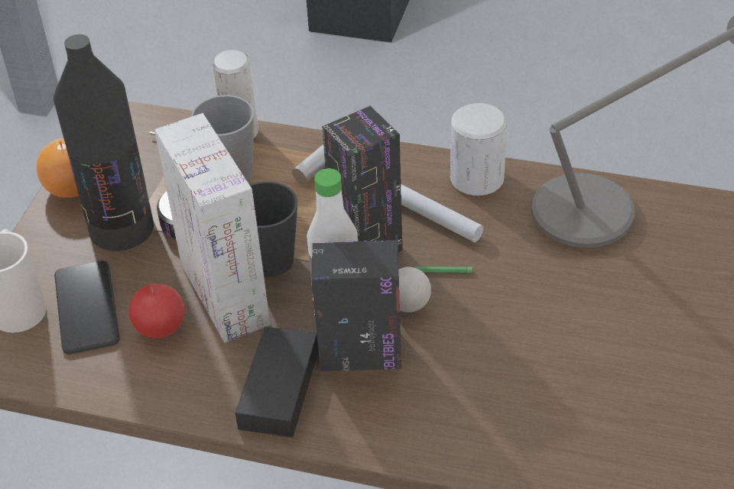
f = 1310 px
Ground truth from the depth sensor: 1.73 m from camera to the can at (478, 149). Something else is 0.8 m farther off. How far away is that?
2.53 m
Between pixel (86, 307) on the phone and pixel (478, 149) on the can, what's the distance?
0.55 m
